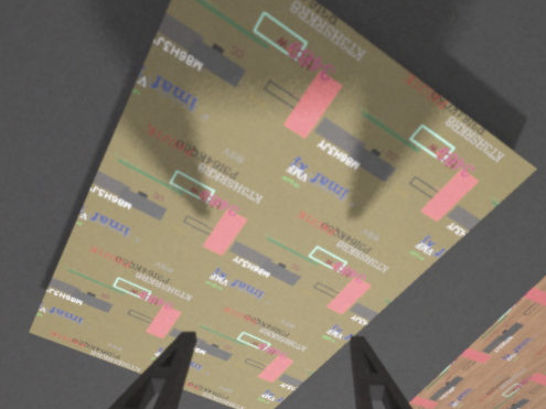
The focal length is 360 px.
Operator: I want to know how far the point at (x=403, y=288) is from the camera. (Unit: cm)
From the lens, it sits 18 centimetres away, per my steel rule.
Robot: The camera is 18 centimetres from the point at (x=403, y=288).
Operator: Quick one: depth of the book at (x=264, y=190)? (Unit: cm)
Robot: The depth is 15.6 centimetres.
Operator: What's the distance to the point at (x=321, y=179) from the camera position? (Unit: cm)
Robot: It's 15.1 centimetres away.
